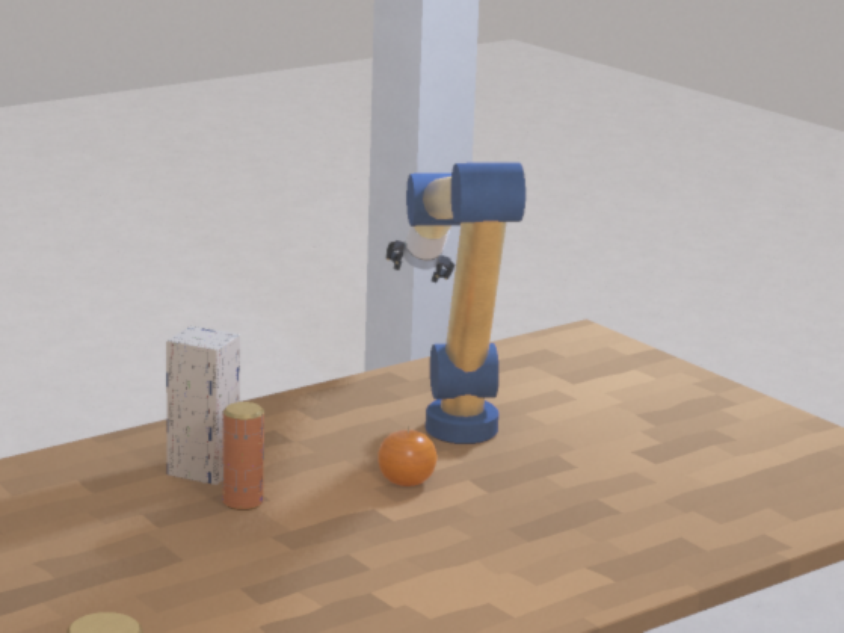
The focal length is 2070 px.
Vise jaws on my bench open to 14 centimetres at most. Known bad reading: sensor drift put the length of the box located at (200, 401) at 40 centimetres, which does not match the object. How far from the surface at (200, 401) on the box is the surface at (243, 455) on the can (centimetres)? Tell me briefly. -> About 12 centimeters.
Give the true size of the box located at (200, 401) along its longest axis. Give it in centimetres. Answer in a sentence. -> It comes to about 20 centimeters.
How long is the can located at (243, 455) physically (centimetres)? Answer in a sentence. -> I'd say 14 centimeters.
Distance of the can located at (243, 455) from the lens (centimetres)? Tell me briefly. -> Around 266 centimeters.
